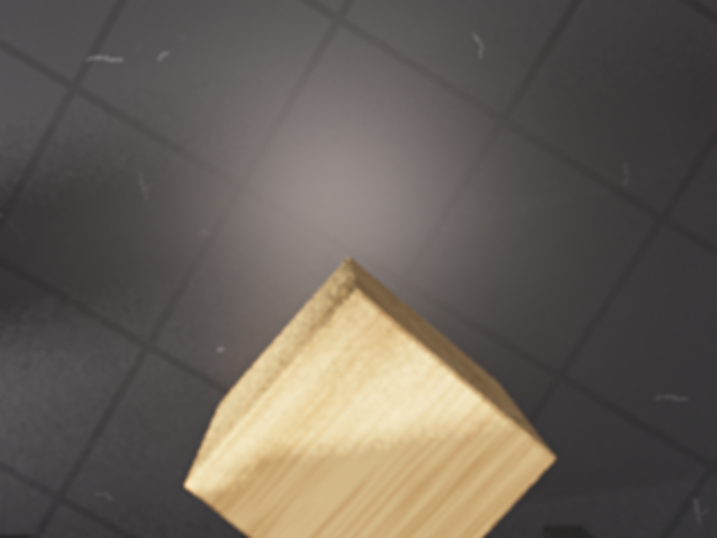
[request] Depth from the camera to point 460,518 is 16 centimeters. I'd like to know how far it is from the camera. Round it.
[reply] 16 centimeters
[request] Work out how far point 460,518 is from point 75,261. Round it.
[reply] 12 centimeters
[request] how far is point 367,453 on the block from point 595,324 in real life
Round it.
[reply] 9 centimeters
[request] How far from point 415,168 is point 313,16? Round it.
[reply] 5 centimeters
